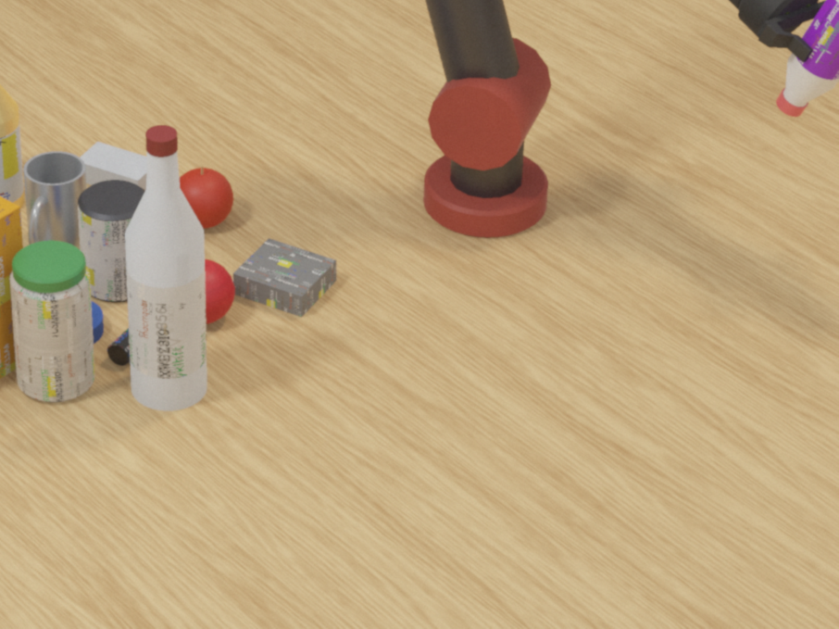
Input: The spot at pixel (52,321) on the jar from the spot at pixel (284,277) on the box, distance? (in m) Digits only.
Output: 0.3
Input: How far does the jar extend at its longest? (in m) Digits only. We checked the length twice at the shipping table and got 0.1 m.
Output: 0.1
